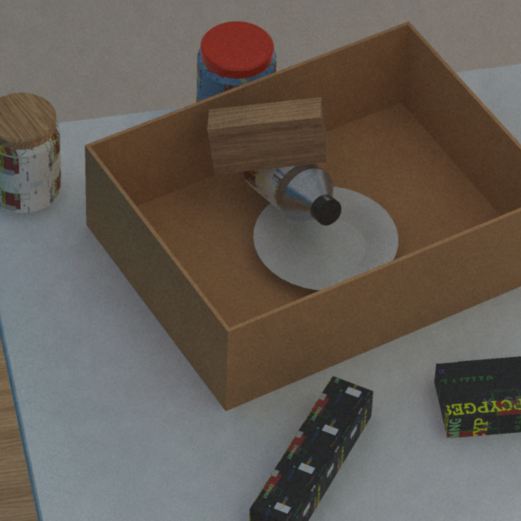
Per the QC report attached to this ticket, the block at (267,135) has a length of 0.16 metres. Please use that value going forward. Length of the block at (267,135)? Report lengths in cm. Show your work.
Actual size: about 16.0 cm (your figure)
So the length is 16.0 cm.
